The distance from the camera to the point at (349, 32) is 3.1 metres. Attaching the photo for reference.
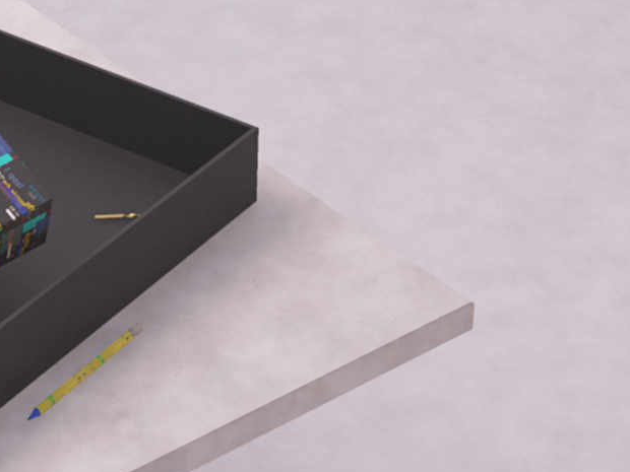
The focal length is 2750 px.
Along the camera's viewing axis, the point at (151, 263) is 1.8 metres out.
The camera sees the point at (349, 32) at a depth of 3.1 metres.
